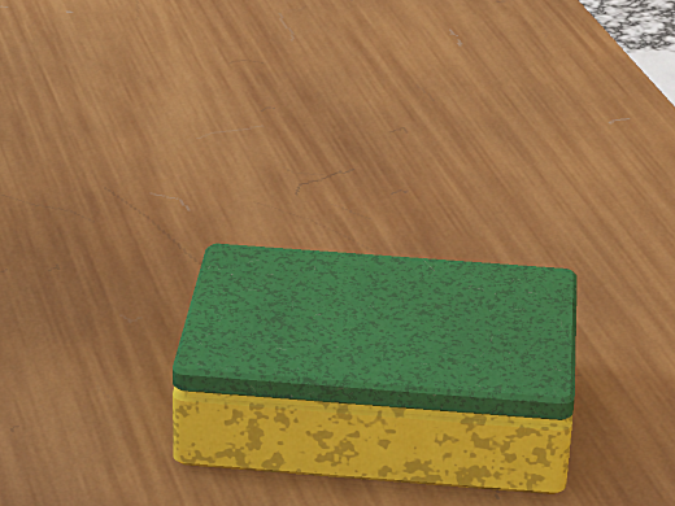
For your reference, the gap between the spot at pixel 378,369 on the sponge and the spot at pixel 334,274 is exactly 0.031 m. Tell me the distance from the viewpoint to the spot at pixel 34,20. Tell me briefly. Depth: 0.559 m.
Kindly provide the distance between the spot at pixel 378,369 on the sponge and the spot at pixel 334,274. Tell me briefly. From what you told me, 0.031 m.
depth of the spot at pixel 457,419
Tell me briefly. Depth: 0.397 m.
